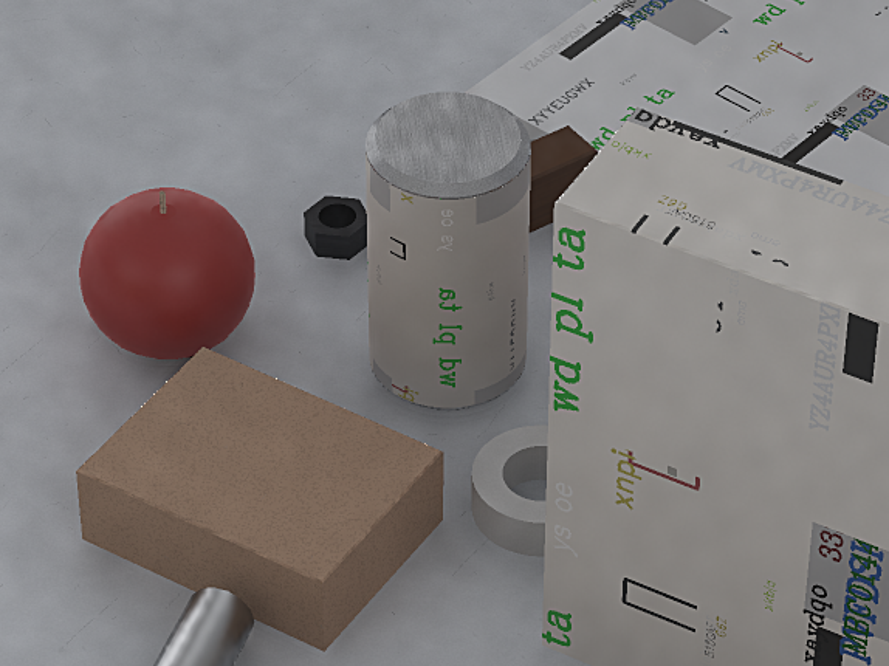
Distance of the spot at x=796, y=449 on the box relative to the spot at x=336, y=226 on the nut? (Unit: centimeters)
38 cm

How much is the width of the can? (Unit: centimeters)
6 cm

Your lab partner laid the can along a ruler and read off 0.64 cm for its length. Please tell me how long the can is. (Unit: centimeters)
About 13 cm, going by the photo. Is 0.64 cm a typo?

